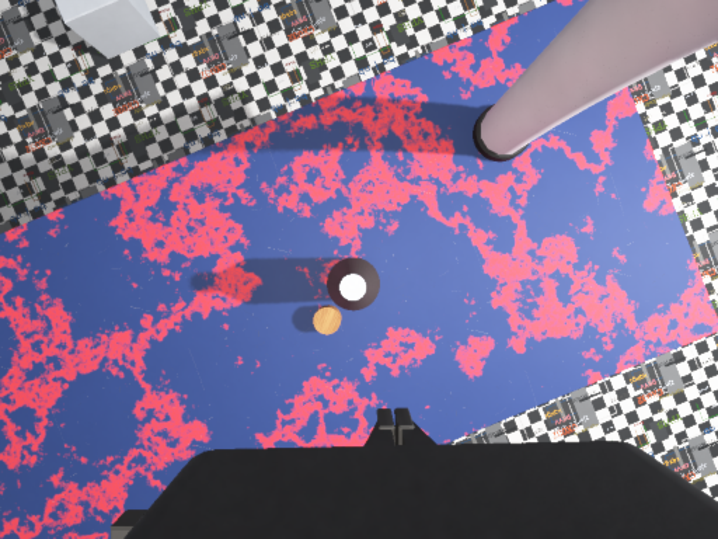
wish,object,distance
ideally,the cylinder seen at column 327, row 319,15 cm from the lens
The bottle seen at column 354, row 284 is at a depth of 41 cm.
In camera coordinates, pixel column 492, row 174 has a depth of 59 cm.
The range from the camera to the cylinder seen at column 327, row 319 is 57 cm.
